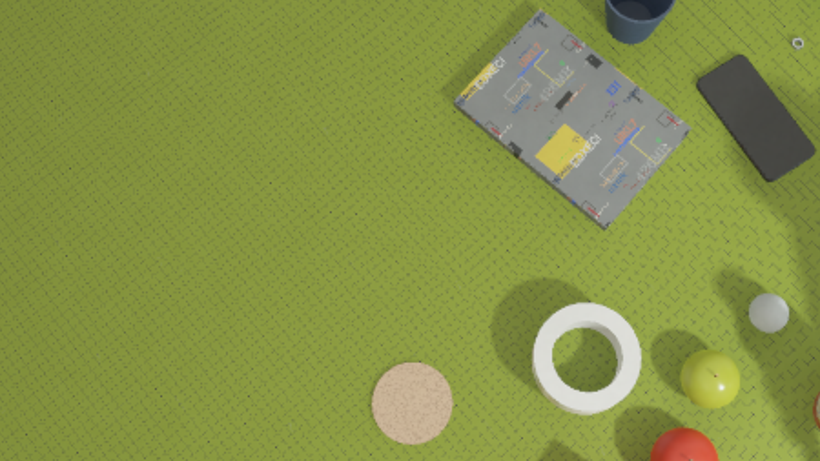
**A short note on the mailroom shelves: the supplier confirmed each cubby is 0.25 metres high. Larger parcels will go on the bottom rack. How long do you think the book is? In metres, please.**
0.23

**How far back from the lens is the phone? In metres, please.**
1.33

